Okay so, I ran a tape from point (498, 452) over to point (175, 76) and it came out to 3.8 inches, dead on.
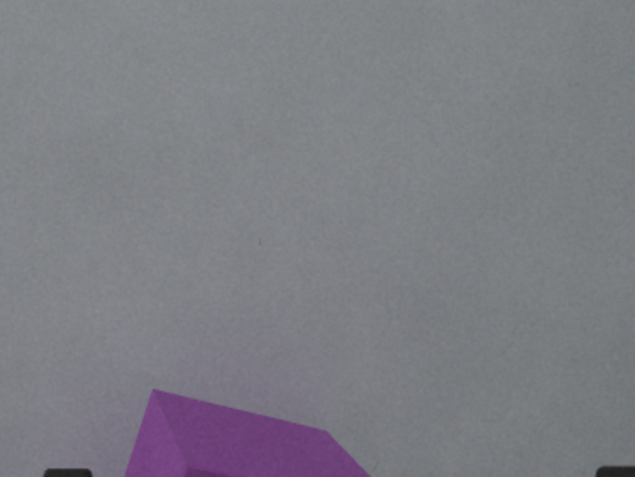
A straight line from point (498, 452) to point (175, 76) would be 3.8 inches long.
